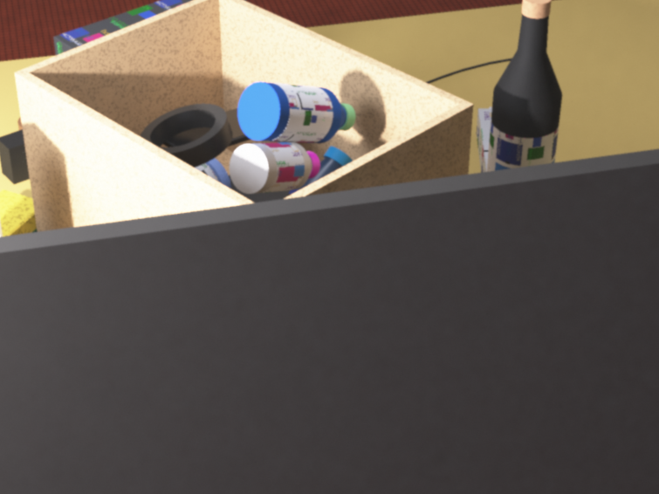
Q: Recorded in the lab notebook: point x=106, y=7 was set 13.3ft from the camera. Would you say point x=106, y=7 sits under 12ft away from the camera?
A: no
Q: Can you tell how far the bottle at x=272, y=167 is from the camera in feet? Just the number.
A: 4.6
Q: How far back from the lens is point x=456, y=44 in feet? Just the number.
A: 6.7
